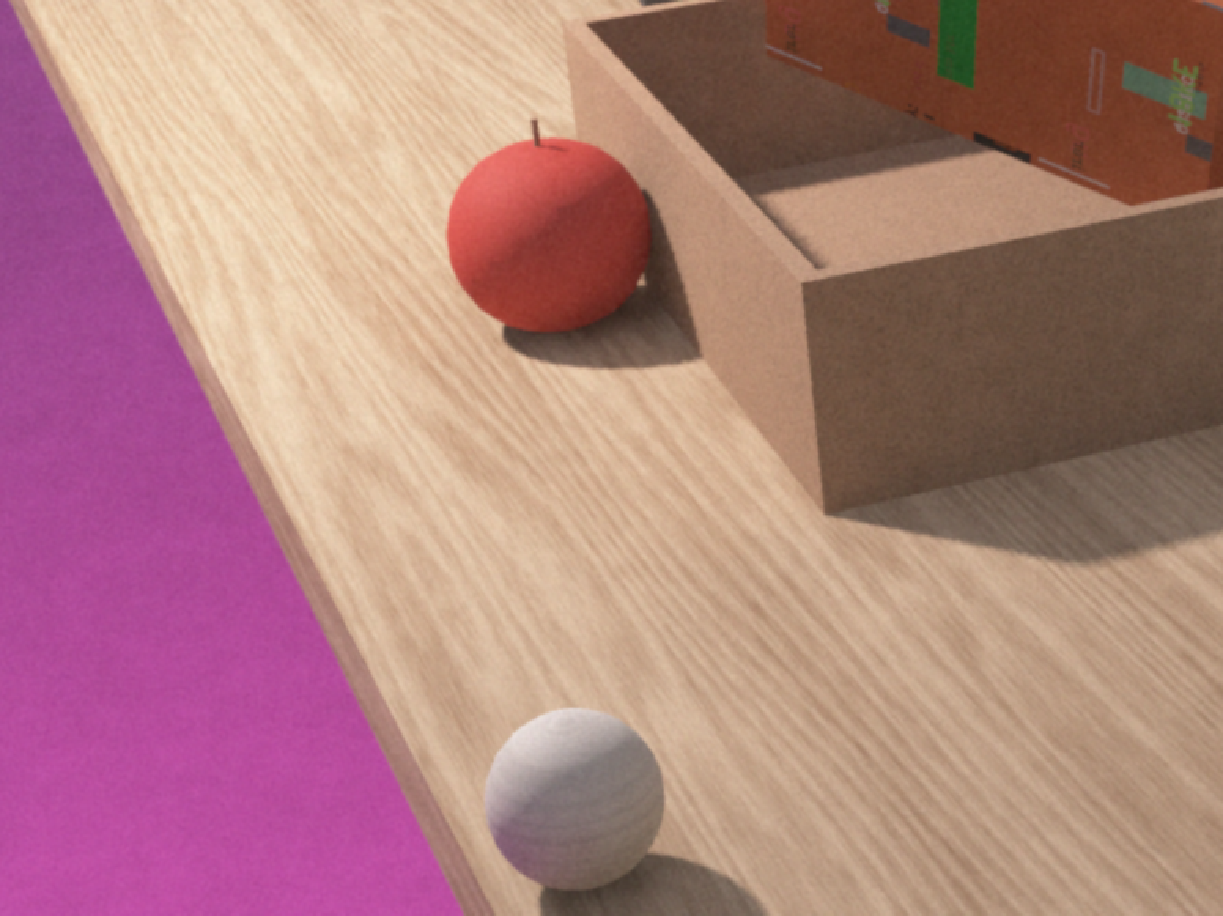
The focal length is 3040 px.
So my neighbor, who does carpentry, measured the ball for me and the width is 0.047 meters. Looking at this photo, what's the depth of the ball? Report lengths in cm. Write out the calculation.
True size = 4.7 cm (given)
Edge pixels: (510, 863), (638, 735)
Apparent size = √((638 − 510)² + (863 − 735)²) = 181 px
Distance = focal length × true size ÷ apparent size = 3040 × 4.7 ÷ 181 = 78.9 cm
